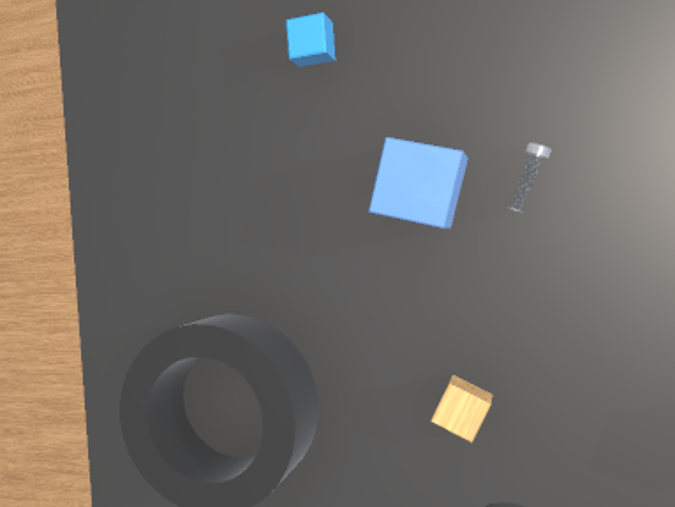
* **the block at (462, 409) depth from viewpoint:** 382 millimeters
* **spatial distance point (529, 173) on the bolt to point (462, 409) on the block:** 135 millimeters
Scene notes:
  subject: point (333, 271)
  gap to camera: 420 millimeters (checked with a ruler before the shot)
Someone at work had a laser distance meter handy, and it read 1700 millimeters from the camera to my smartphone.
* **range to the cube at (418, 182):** 365 millimeters
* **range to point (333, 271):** 420 millimeters
